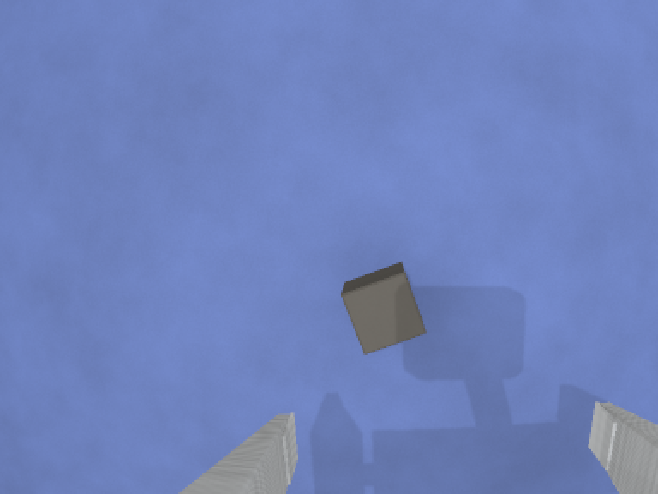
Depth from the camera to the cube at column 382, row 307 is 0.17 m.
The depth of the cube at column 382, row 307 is 0.17 m.
